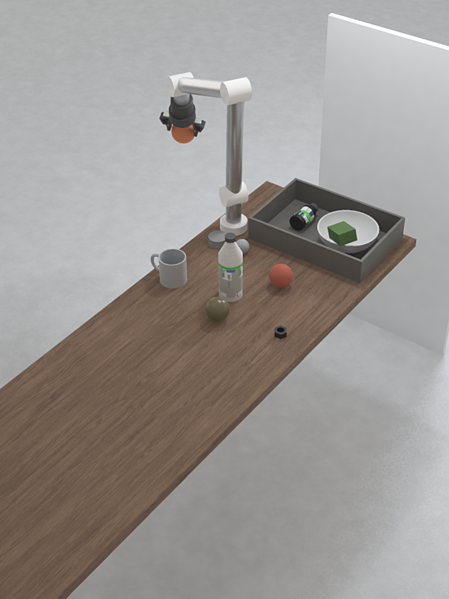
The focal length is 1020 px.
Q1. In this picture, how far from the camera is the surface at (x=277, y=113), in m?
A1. 5.08

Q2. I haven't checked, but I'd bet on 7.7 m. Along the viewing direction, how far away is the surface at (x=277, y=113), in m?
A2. 5.08

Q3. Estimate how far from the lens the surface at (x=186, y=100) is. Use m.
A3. 3.13

